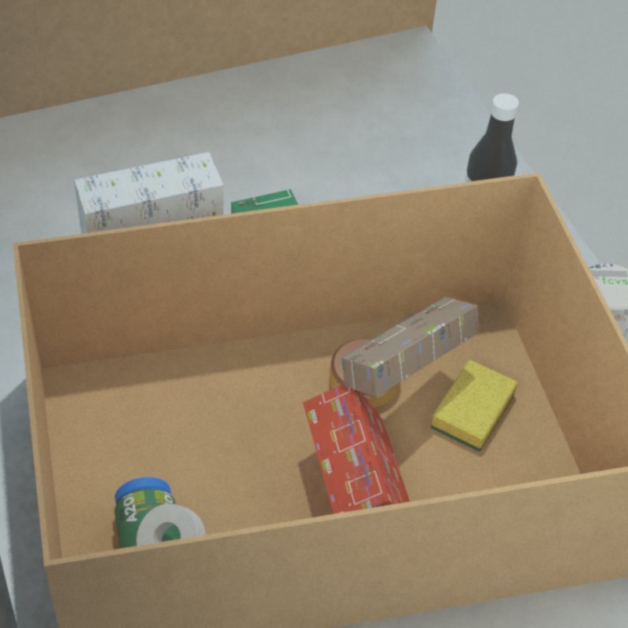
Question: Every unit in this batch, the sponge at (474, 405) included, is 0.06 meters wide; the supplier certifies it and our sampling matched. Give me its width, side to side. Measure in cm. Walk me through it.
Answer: Physical size ~ 6.0 cm (your figure)
So the width is 6.0 cm.
